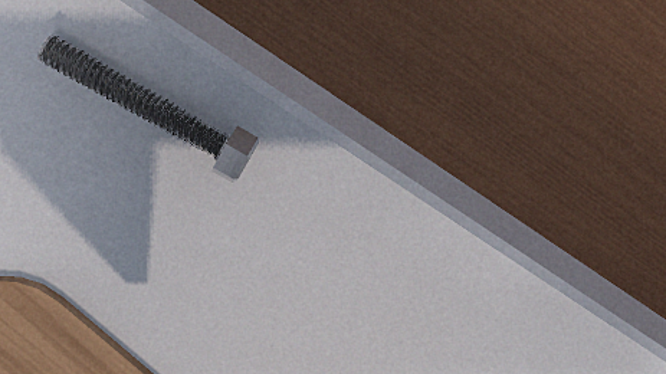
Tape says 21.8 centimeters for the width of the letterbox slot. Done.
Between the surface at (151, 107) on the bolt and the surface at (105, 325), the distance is 5.4 centimeters.
